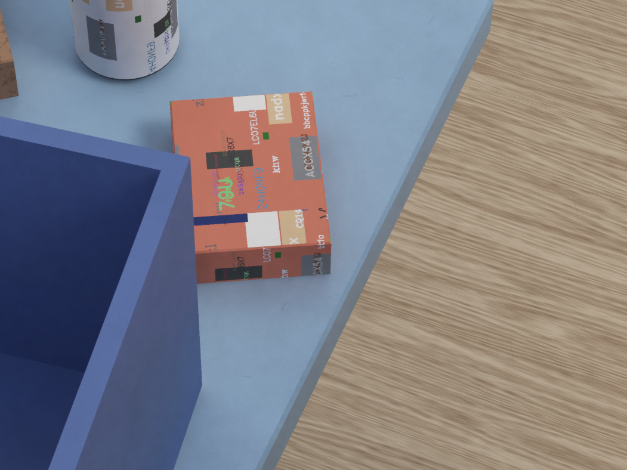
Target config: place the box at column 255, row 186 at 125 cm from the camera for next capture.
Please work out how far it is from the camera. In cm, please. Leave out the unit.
105.5
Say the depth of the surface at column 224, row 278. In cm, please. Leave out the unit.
105.2
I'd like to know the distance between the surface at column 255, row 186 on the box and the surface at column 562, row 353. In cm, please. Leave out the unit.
91.7
